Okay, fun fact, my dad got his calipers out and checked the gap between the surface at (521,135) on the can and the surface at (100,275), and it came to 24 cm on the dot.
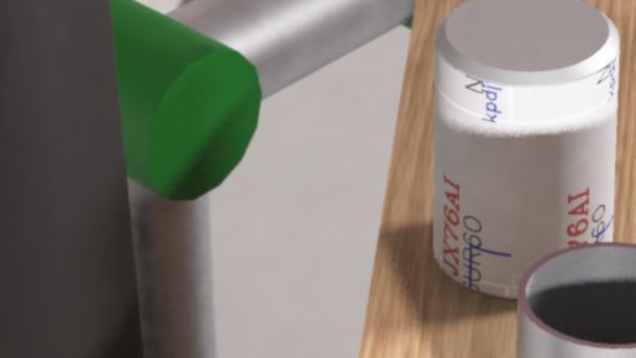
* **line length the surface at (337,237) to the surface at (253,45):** 41 cm
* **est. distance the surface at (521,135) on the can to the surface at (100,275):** 24 cm
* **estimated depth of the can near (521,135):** 138 cm
